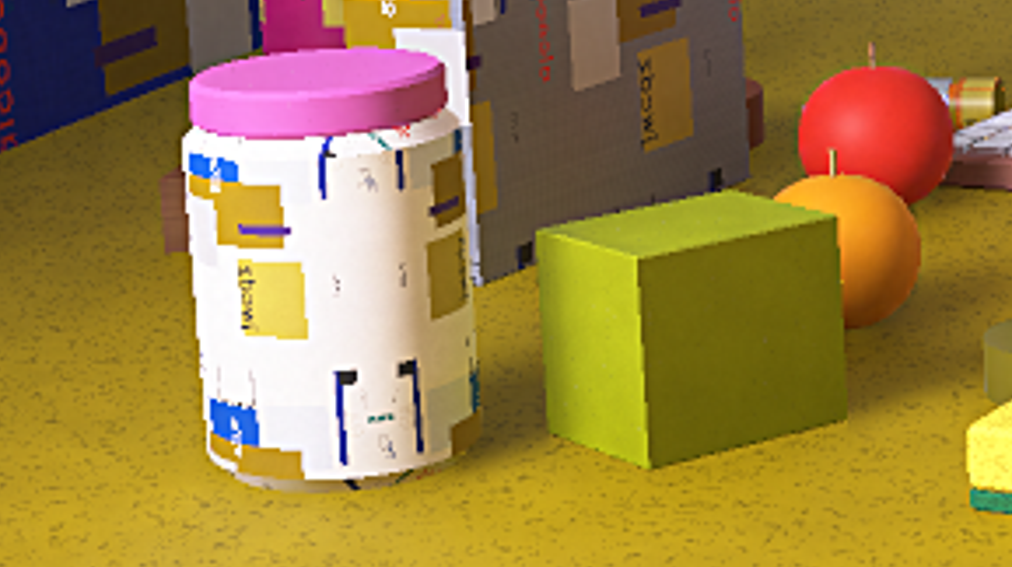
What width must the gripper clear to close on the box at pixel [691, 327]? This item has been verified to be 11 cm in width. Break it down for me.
Physical size ≈ 11.0 cm (your figure)
Answer: 11.0 cm
